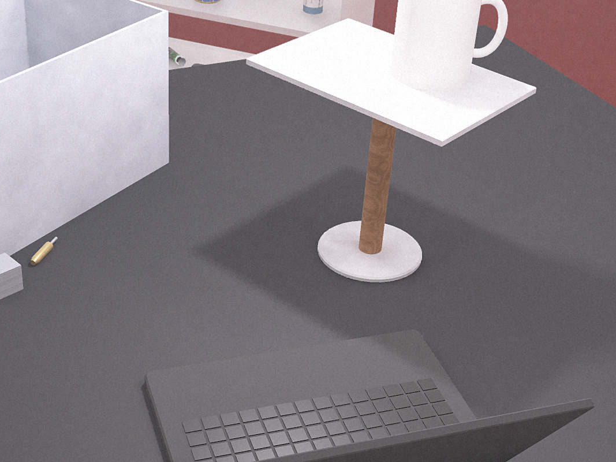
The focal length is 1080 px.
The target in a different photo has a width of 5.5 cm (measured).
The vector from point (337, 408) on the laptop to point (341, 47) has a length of 42.9 cm.
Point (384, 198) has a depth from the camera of 127.8 cm.
